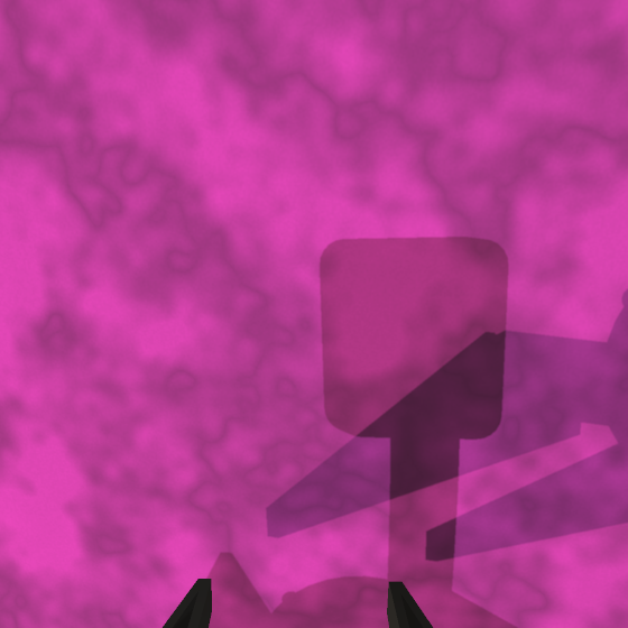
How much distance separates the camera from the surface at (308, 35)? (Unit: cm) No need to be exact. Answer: 12 cm
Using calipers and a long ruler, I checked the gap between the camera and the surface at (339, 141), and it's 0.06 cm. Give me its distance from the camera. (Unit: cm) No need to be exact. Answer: Roughly 12 cm. The 0.06 cm figure must have the wrong number or unit.
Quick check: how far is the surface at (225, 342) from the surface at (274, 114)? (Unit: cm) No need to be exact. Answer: 5 cm
